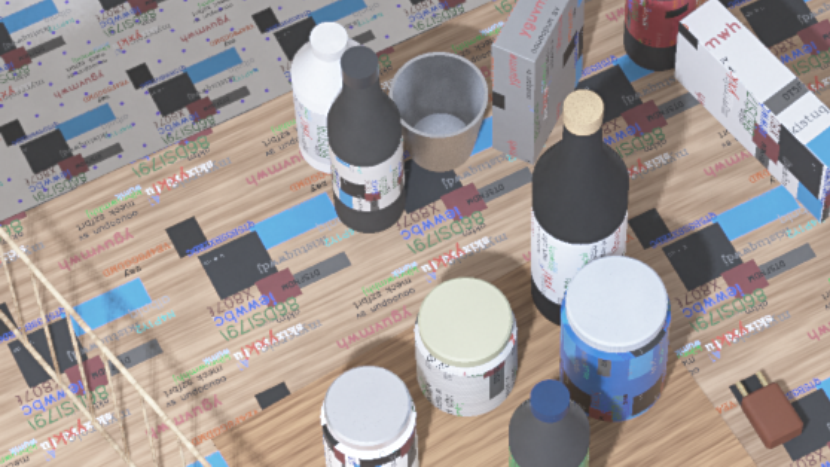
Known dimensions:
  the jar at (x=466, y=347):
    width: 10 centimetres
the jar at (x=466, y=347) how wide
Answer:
10 centimetres.
